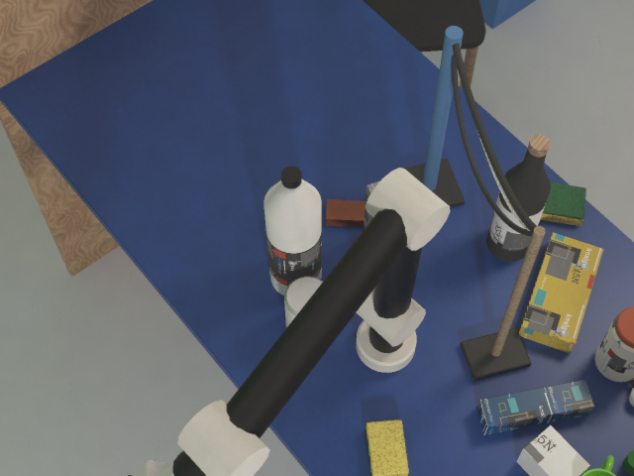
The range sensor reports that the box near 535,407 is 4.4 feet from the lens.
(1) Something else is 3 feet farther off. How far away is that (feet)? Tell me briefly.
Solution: That would be 7.4 feet.
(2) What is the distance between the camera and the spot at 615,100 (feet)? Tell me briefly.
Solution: The distance between the lens and the spot at 615,100 is 7.9 feet.
